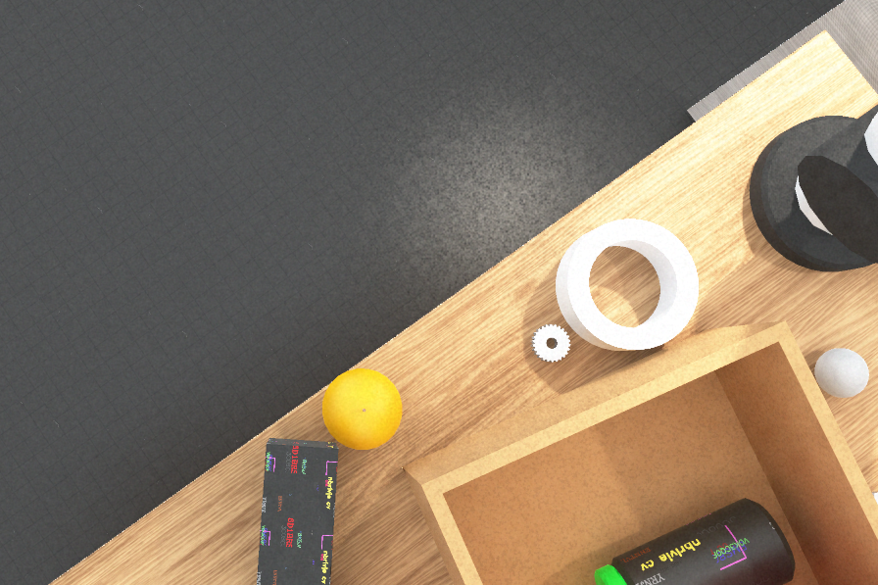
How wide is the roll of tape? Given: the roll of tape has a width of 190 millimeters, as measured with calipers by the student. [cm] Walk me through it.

True size ≈ 19.0 cm (from the question)
No estimate is needed, so the answer is 19.0 cm.
